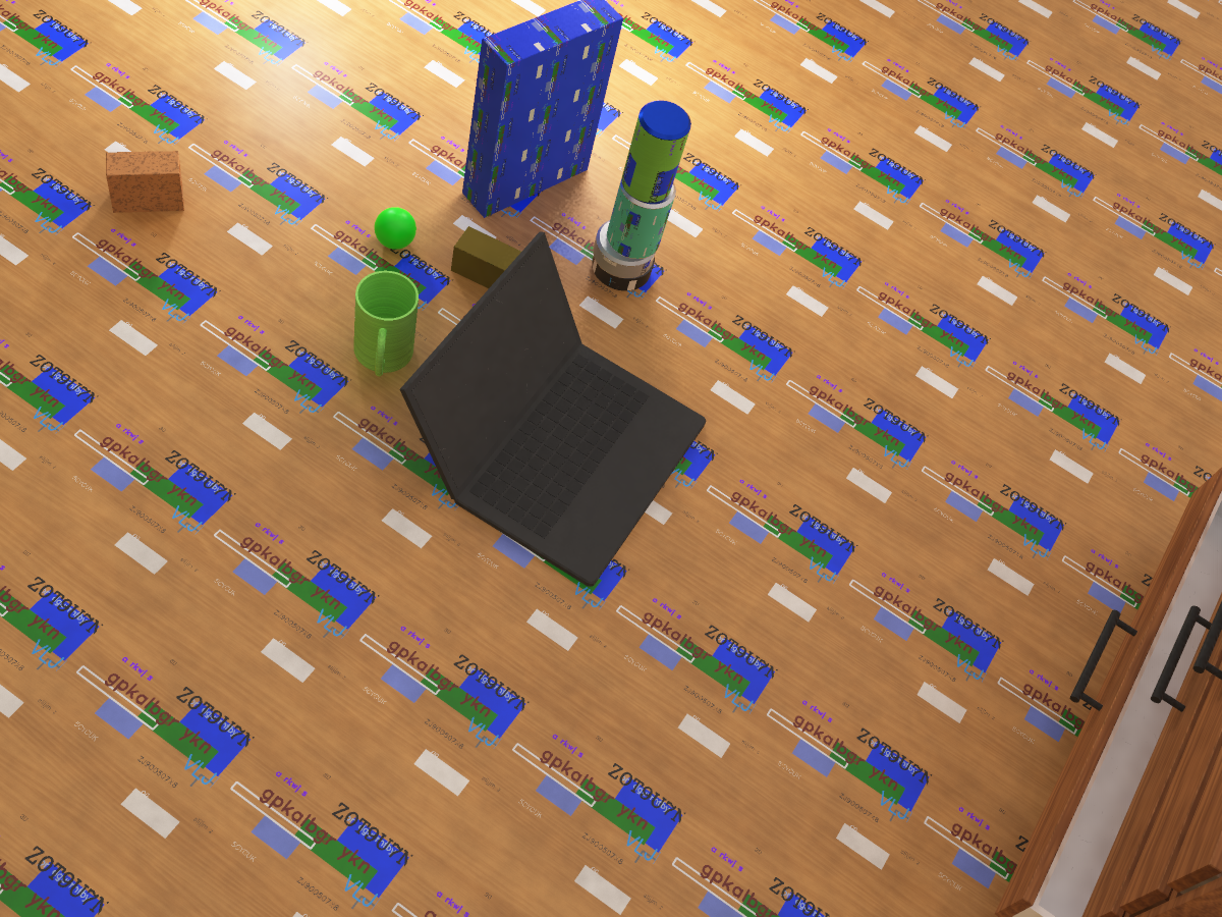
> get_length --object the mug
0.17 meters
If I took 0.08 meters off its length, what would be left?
0.09 meters
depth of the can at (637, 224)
2.34 meters
